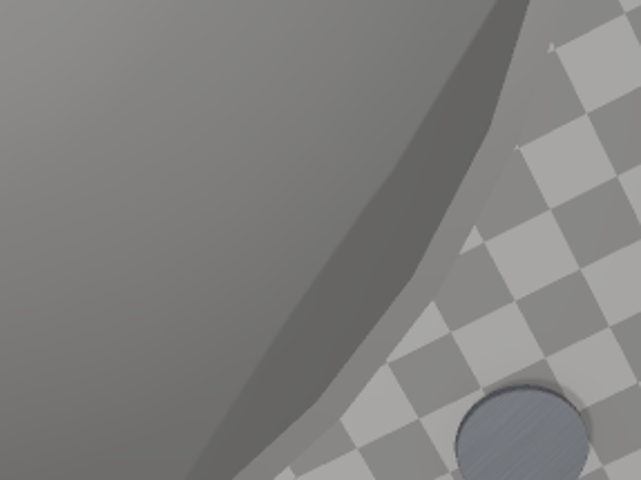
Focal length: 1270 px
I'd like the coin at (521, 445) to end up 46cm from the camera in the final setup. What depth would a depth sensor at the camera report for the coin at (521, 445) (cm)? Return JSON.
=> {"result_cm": 20.2}
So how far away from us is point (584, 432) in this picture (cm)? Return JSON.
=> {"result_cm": 20.2}
